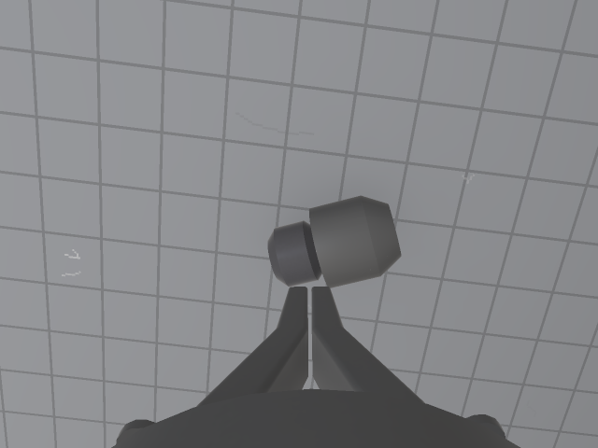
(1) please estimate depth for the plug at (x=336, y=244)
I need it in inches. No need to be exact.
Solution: 6 inches
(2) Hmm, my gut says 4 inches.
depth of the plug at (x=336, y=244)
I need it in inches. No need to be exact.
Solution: 6 inches
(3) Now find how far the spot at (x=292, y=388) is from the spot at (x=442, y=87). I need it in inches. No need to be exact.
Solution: 4 inches
